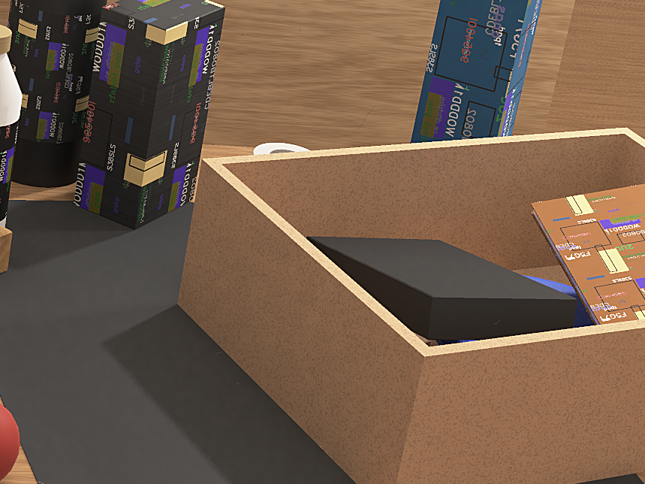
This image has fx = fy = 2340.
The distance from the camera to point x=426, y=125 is 2 meters.
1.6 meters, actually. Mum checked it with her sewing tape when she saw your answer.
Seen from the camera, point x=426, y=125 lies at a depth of 1.6 meters.
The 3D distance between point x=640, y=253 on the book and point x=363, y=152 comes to 0.2 meters.
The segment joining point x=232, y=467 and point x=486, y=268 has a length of 0.2 meters.
